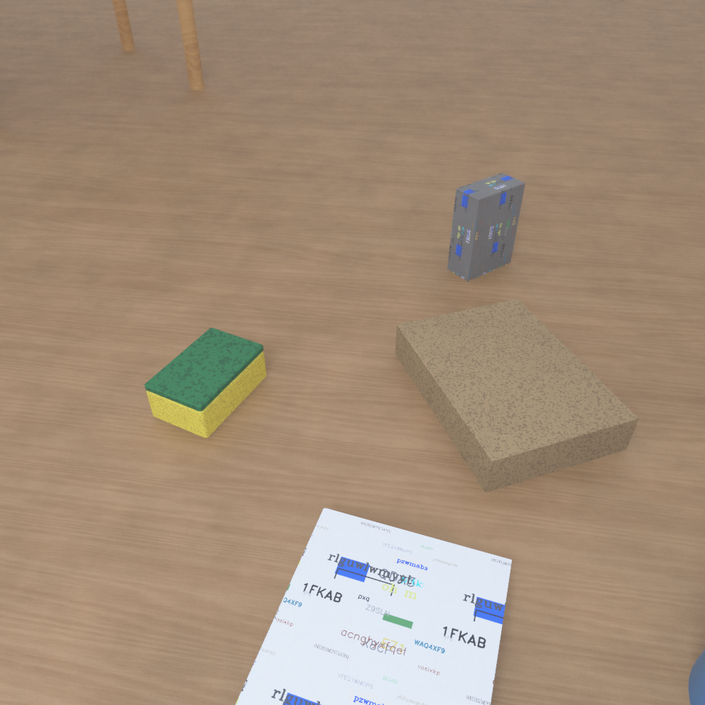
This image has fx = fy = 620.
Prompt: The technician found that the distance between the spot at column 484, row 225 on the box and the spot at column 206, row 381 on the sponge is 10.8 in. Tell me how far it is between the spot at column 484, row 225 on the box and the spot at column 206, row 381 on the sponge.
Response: 10.8 in

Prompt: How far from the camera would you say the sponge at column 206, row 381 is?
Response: 16 in

